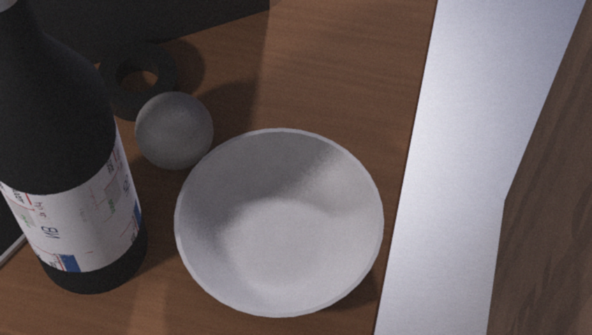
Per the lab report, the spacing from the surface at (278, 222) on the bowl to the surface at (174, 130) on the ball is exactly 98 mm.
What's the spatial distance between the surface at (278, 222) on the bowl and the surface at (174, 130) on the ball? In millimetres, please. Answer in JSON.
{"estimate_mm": 98}
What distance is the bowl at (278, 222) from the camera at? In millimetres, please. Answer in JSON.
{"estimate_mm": 726}
